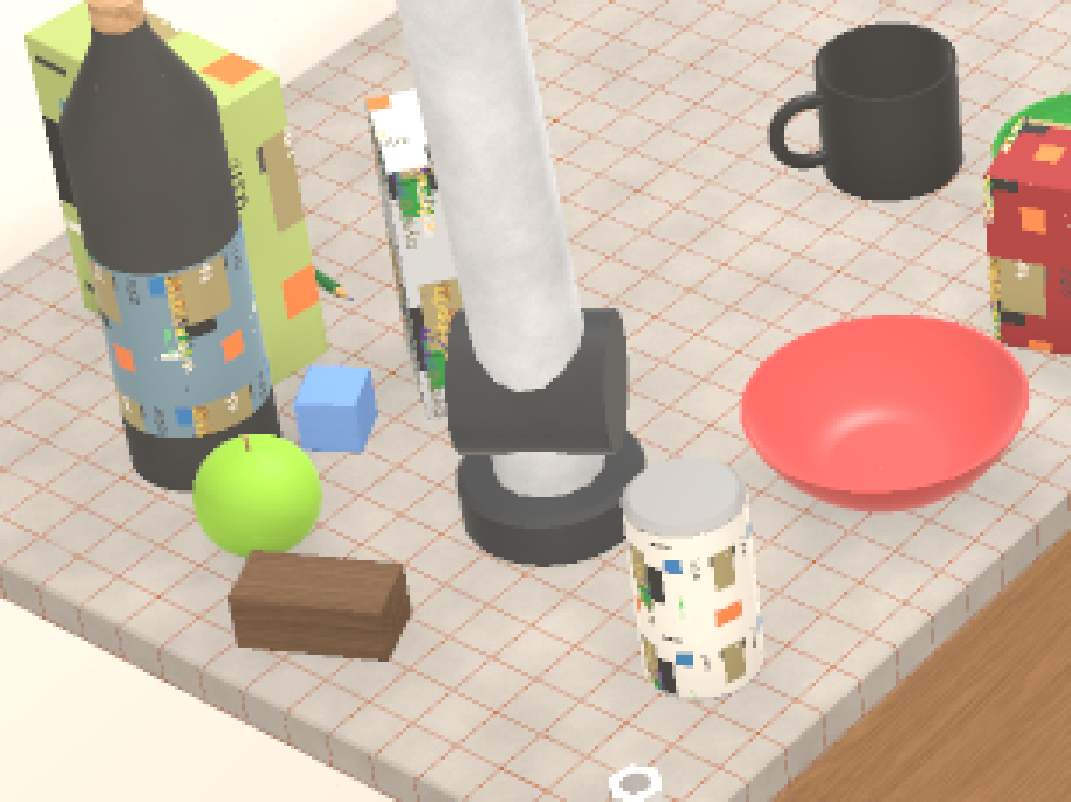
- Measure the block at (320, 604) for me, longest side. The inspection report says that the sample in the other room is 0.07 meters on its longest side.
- 0.1 meters.
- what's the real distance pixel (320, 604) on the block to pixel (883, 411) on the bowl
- 0.36 meters.
